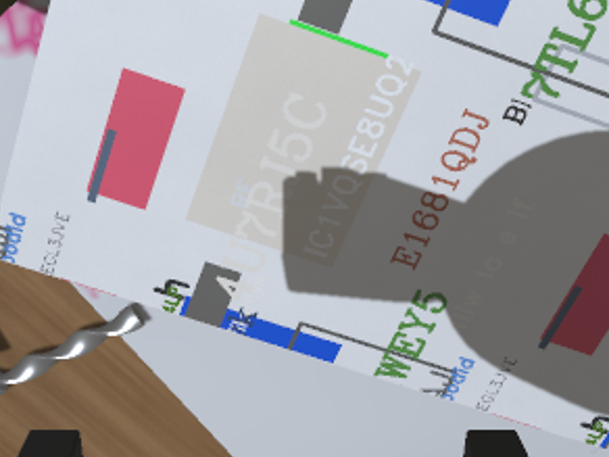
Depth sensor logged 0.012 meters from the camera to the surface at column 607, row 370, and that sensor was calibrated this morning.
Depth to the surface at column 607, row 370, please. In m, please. That 0.012 meters doesn't fit this picture. I'd estimate 0.239 meters.
